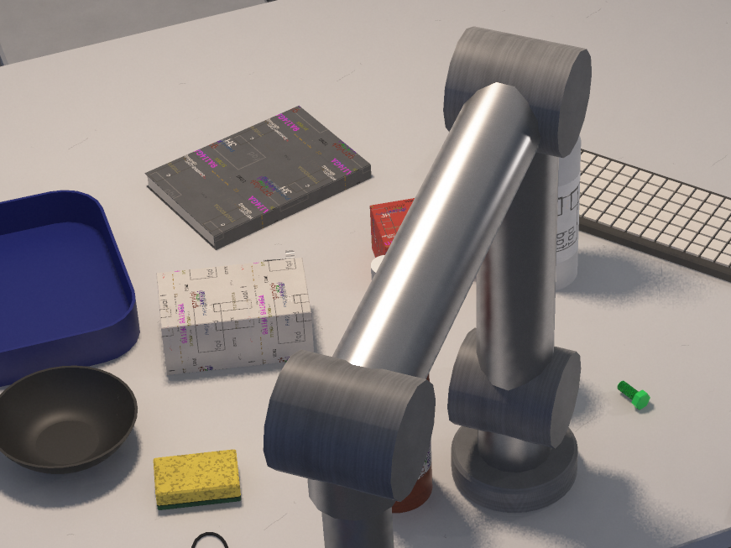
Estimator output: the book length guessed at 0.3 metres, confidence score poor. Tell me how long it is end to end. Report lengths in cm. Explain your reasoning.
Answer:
Depth ≈ 278.6 cm
Edge pixels: (175, 213), (340, 140)
Size in the image = √((340 − 175)² + (213 − 140)²) = 180 px
Focal length ≈ 2330 px
Real size = depth × size in the image / focal length = 278.6 × 180 / 2330 = 21.5 cm
